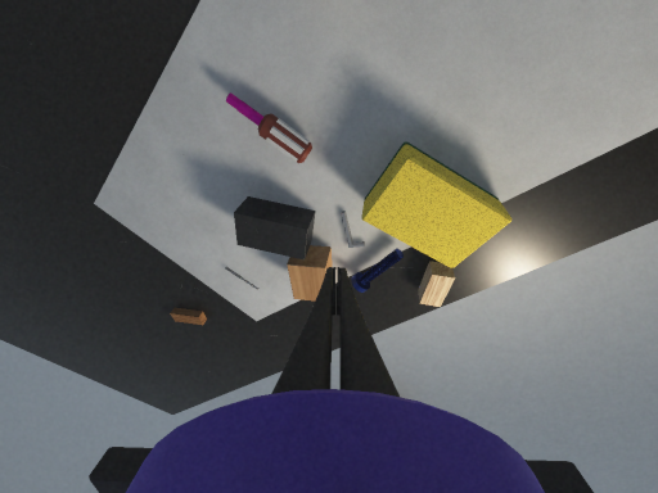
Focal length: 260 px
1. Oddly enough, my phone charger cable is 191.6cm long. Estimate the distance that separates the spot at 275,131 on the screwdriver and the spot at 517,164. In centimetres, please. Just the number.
19.2
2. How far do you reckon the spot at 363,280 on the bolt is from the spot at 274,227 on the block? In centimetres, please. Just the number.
11.6
